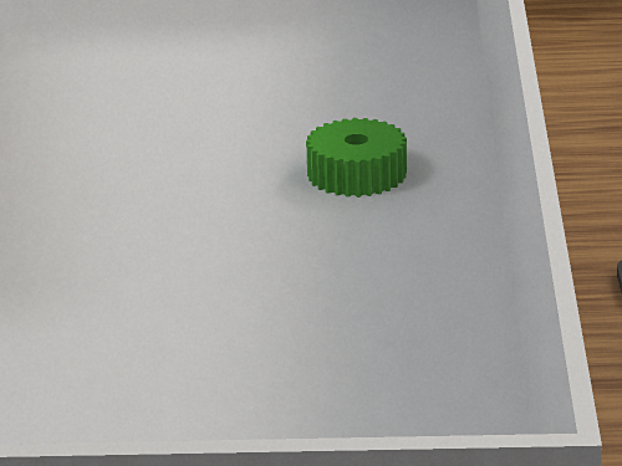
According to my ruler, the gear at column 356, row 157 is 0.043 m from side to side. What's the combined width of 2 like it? 0.086 m.
